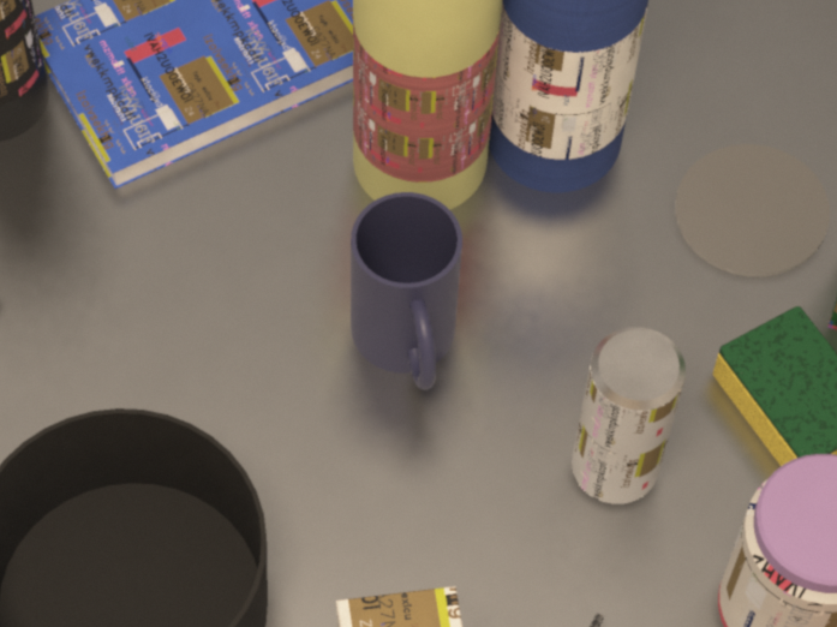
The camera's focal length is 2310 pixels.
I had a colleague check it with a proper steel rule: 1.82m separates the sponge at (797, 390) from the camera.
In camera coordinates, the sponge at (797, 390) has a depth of 1.82m.
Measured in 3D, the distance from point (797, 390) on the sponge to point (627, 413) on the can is 0.21m.
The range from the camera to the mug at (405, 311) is 1.8m.
